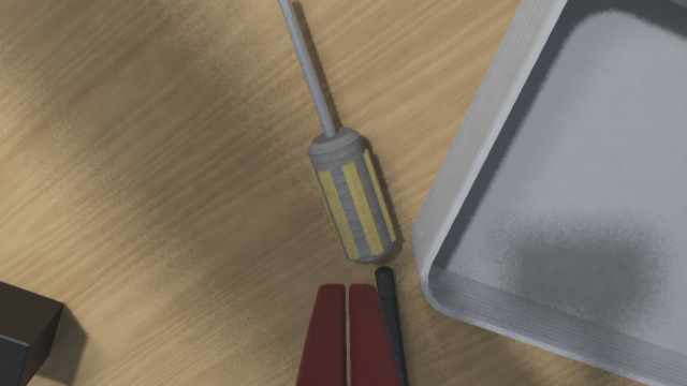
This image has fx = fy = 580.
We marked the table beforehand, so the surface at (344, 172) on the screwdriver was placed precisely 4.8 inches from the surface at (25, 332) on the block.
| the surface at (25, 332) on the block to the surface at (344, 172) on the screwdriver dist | 4.8 inches |
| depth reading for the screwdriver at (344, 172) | 6.9 inches |
